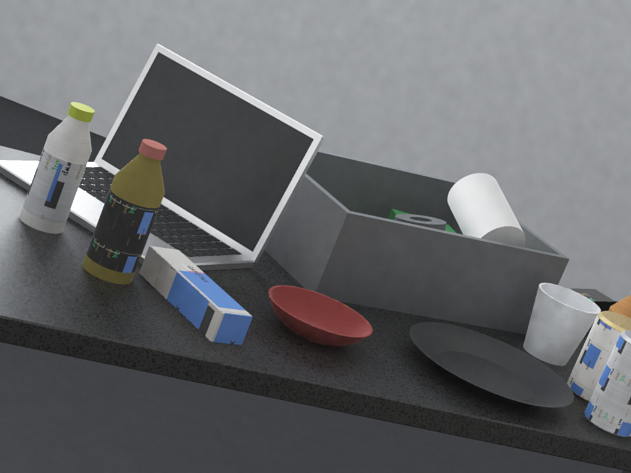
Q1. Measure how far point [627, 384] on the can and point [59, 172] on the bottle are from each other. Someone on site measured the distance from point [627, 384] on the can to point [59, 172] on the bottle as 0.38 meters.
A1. 0.38 meters

